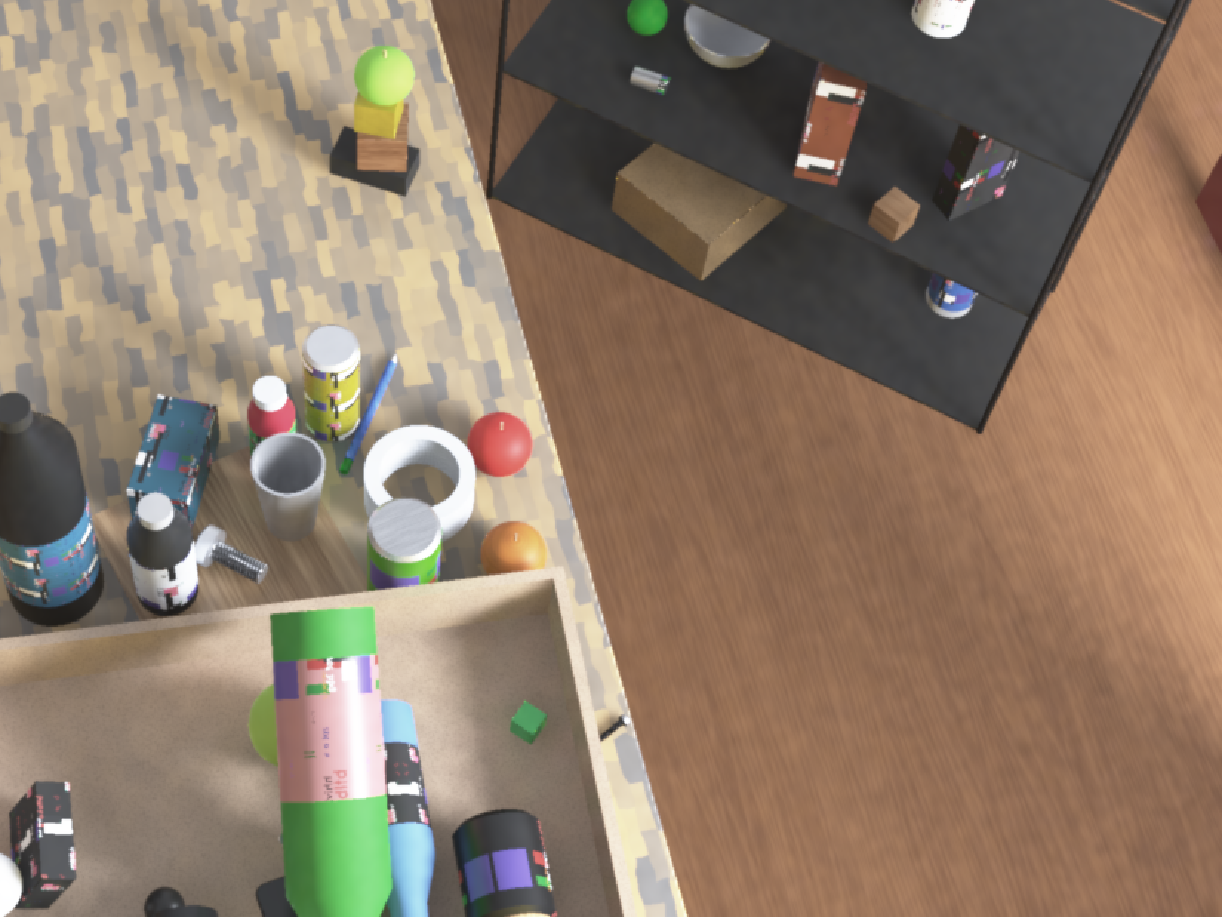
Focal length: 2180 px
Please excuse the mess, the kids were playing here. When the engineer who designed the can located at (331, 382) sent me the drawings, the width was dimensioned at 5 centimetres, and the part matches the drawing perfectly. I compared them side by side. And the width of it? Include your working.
True size ≈ 5.0 cm, as given
There's nothing to calculate: the width is 5.0 cm.
